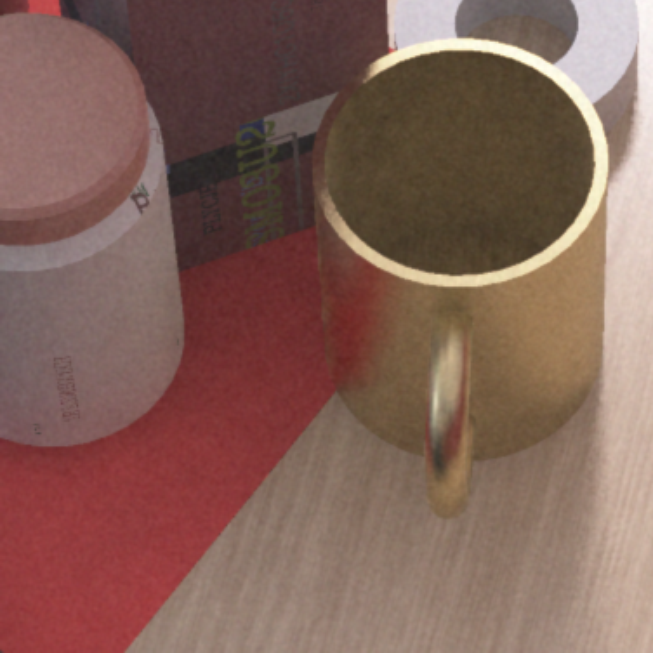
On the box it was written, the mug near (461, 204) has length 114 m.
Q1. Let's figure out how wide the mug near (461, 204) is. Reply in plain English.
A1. Around 69mm across.

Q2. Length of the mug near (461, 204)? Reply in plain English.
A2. 114 m can't be right. It looks like about 114mm.

